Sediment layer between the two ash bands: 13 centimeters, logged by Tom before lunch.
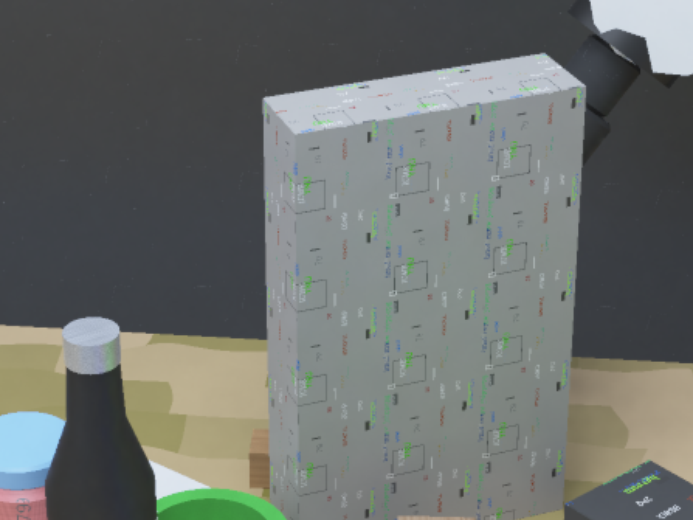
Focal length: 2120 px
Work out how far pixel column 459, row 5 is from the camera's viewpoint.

About 160.6 centimeters

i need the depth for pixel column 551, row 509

About 136 centimeters

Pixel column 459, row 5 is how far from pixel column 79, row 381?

About 61.1 centimeters

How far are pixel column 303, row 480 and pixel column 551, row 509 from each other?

About 17.9 centimeters

